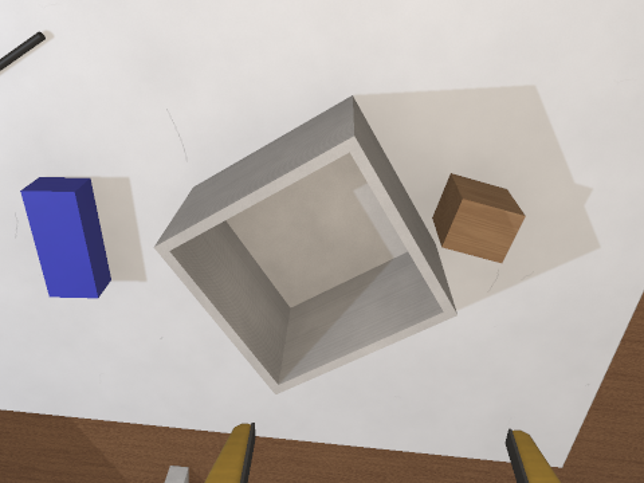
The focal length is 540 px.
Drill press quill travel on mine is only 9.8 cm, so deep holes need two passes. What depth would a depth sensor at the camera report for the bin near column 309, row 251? around 37.9 cm
